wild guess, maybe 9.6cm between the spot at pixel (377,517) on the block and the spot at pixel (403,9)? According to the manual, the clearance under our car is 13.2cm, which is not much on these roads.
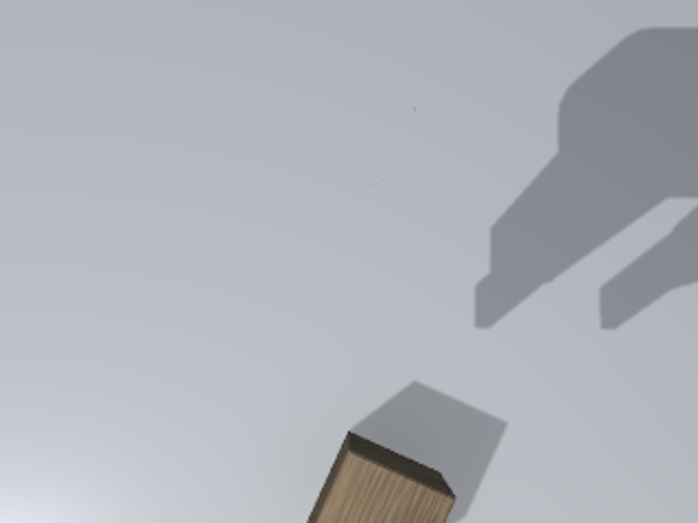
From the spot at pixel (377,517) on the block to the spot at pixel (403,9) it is 19.7cm.
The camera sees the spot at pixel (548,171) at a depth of 27.3cm.
